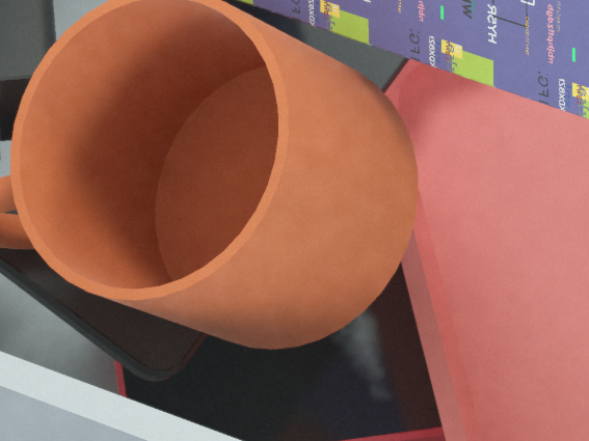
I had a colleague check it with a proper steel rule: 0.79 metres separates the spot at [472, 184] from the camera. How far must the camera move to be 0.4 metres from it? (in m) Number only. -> 0.39
